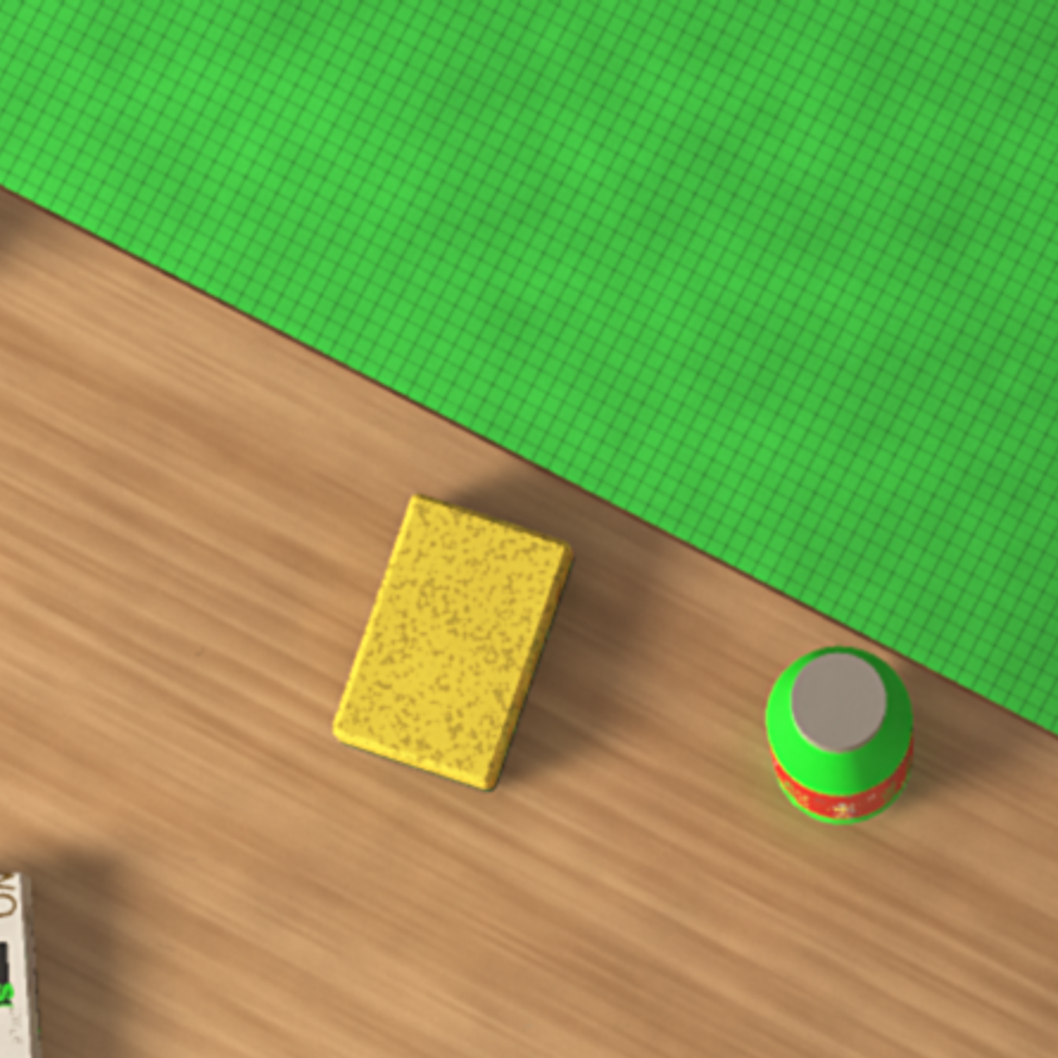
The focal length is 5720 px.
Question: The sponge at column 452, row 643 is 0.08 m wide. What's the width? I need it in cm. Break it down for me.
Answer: Real size ≈ 8.0 cm, as given
There's nothing to calculate: the width is 8.0 cm.
